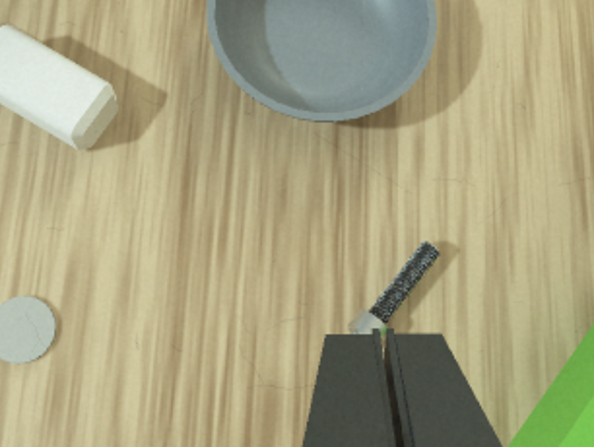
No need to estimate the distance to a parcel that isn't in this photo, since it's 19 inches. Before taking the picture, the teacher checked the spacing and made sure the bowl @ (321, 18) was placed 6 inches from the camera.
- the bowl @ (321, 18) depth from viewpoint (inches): 6
